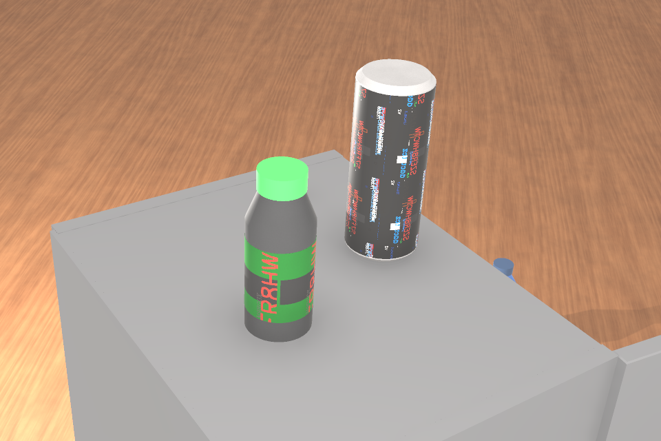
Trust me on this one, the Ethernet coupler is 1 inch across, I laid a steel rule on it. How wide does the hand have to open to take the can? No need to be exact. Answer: 2 inches
